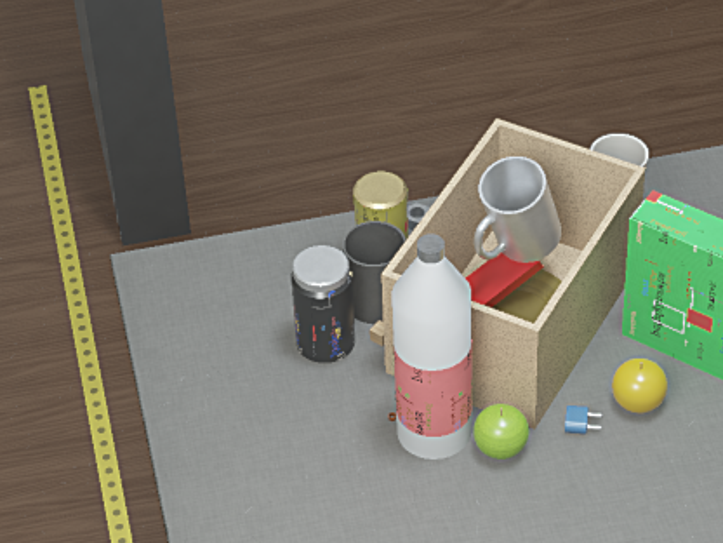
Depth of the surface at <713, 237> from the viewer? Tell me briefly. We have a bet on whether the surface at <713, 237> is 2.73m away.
Looks like 2.61m.
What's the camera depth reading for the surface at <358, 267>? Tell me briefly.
The surface at <358, 267> sits about 2.74m away.
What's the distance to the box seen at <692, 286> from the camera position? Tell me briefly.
Maybe 2.65m.
